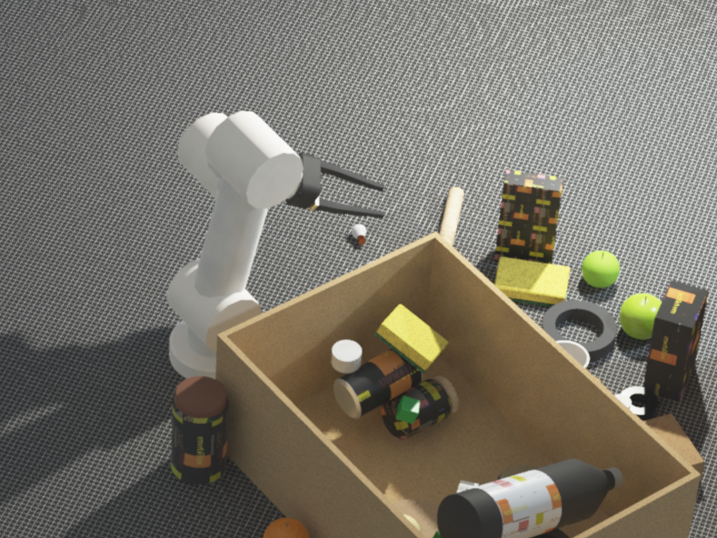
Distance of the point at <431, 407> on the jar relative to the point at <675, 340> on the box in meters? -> About 0.38 metres.
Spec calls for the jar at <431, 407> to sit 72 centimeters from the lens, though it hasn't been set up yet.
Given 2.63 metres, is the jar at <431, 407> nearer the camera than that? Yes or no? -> No.
